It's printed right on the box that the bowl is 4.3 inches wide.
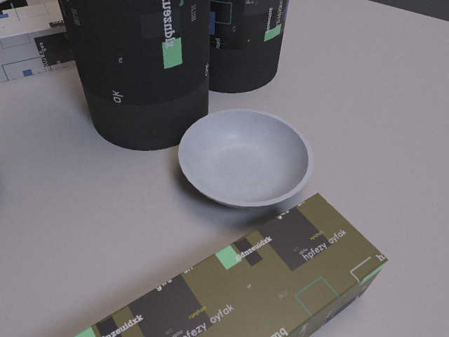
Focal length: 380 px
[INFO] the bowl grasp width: 4.3 inches
